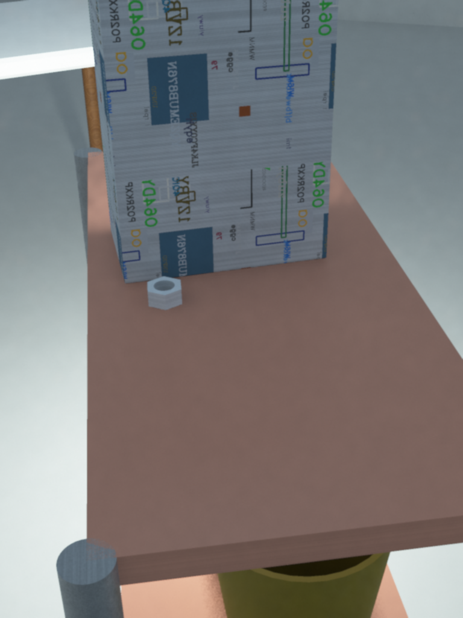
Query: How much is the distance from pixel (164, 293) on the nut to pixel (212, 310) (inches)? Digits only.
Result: 0.9
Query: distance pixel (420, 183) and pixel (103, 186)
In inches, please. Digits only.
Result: 62.1
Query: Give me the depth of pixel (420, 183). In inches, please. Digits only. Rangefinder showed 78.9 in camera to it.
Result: 78.9
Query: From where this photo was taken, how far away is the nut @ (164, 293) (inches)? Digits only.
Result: 15.7
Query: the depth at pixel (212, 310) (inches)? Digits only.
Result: 15.8
